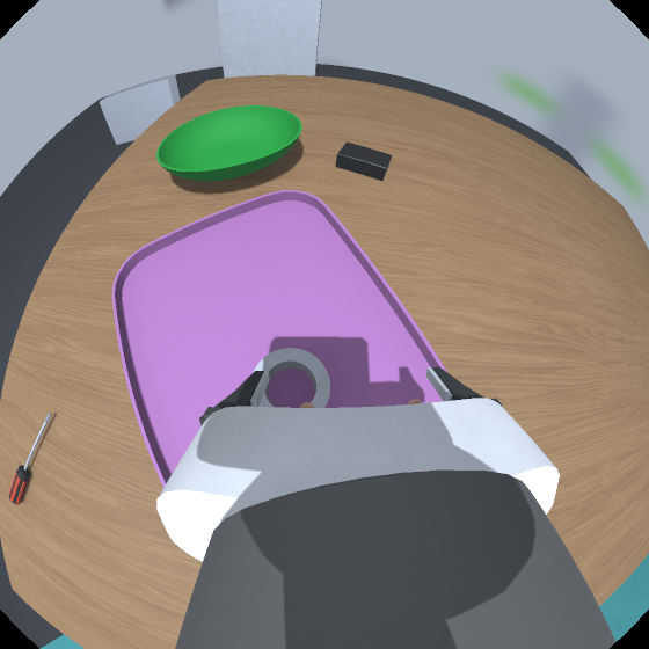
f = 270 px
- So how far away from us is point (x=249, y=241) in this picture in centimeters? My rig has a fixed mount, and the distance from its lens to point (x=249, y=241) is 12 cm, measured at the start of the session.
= 12
